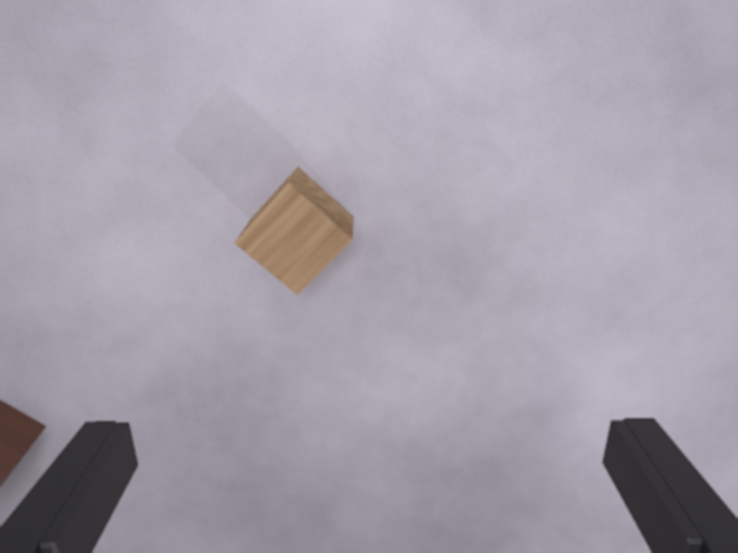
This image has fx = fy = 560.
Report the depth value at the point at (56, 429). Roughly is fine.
About 26 cm
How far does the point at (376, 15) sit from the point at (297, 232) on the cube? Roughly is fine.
About 8 cm
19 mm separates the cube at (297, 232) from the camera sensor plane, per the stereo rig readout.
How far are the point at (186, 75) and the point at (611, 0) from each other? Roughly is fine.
About 15 cm
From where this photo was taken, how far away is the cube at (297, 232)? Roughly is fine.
I think there's been a mix-up: it looks like 19 cm, not 19 mm.
